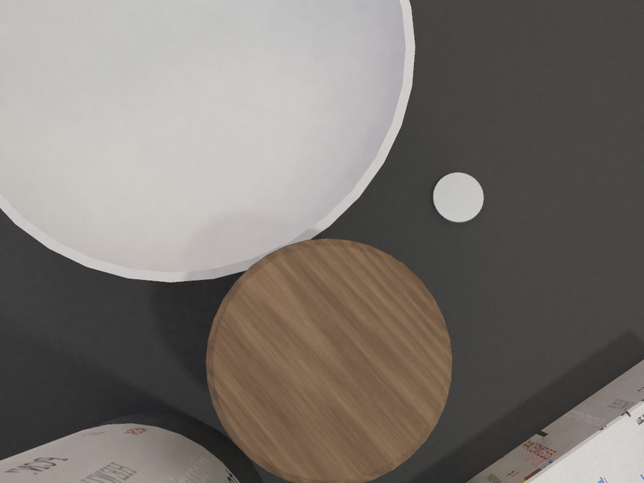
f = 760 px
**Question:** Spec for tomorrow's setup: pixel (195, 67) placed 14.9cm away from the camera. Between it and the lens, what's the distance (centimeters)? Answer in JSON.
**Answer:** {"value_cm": 28.8}

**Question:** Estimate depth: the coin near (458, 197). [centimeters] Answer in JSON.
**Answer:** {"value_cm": 28.4}

